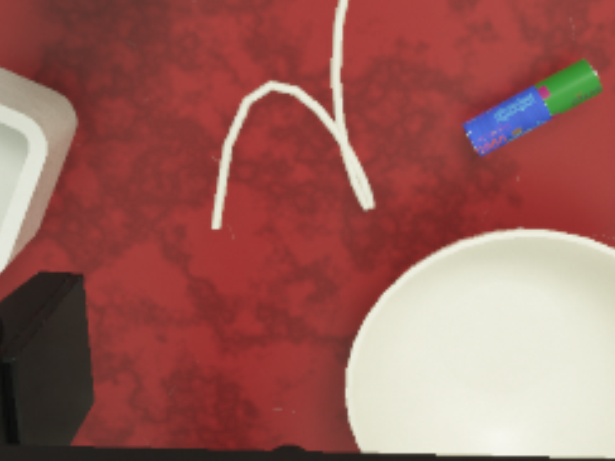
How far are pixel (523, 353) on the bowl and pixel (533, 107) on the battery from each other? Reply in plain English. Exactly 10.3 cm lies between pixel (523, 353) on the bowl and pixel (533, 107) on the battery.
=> I get 10.3 cm.
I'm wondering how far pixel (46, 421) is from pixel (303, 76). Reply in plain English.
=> 21.6 cm
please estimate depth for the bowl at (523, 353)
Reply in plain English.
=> 32.4 cm from the camera.
